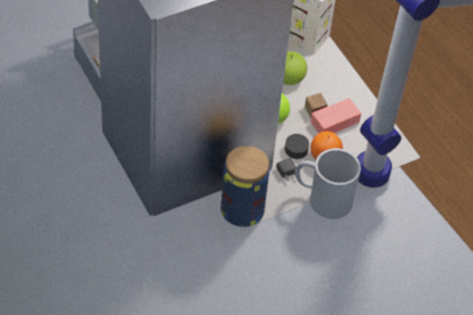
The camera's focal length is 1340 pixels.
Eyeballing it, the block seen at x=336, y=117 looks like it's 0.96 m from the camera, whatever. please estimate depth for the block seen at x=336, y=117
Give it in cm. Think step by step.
True span ≈ 5.3 cm
Edges: (330, 105), (341, 129)
Span in pixels = √((341 - 330)² + (129 - 105)²) = 26 px
Distance = focal length · true span / span in pixels = 1340 · 5.3 / 26 = 273.2 cm
